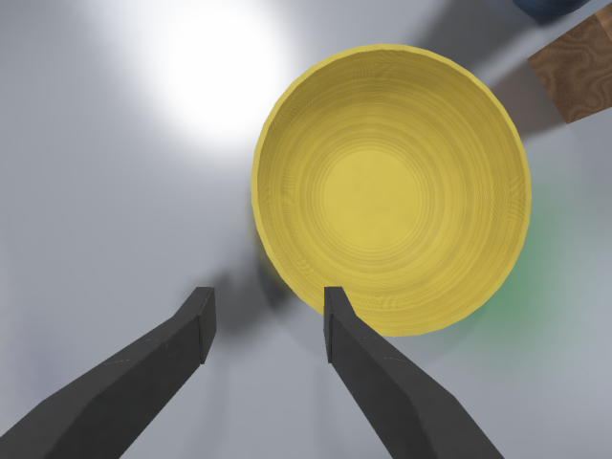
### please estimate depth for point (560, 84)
approx. 26.2 cm

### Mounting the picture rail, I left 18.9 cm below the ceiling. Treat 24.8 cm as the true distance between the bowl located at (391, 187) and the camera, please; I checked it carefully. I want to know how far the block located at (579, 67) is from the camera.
approx. 24.5 cm

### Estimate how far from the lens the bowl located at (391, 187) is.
24.8 cm

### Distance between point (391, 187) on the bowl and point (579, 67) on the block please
approx. 13.7 cm

